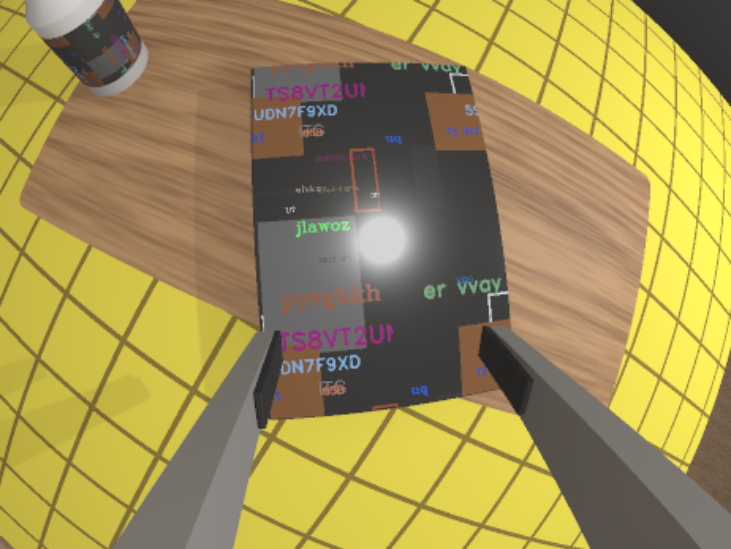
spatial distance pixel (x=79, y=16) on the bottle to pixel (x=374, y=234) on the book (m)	0.226
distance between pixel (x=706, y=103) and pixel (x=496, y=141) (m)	0.4
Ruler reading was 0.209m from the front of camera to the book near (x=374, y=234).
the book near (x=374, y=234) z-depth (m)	0.209
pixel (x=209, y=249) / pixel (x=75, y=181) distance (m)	0.126
